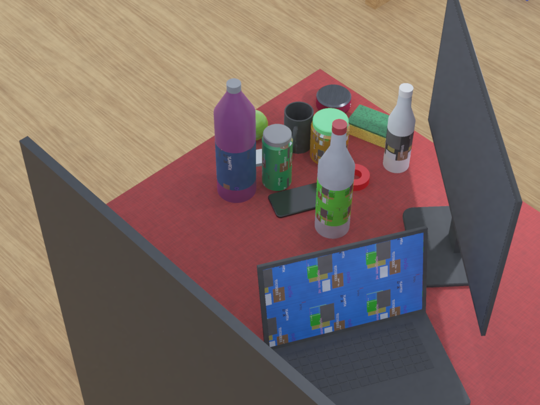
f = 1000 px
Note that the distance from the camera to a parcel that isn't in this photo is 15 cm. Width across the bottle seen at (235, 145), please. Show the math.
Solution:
Depth ≈ 212.0 cm
Edges: (214, 141), (255, 140)
Apparent span = sqrt((255 - 214)^2 + (141 - 140)^2) = 41 px
True span = depth * apparent span / focal length = 212.0 * 41 / 1000 = 8.7 cm
